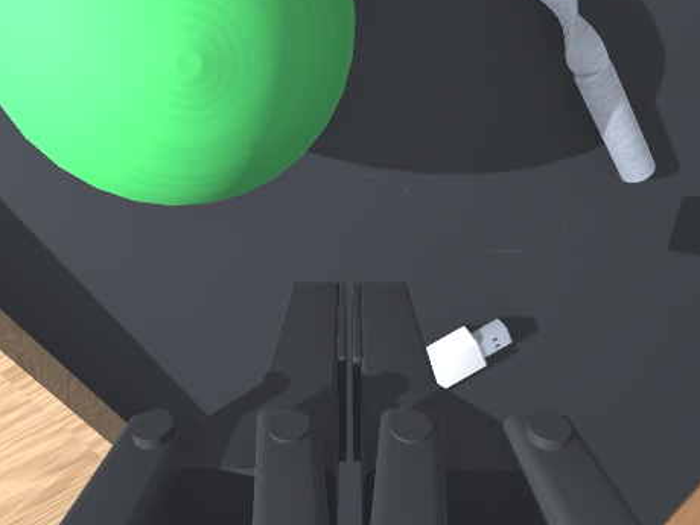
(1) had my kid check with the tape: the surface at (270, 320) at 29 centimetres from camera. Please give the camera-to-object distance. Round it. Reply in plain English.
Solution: The camera is 29 centimetres from the surface at (270, 320).
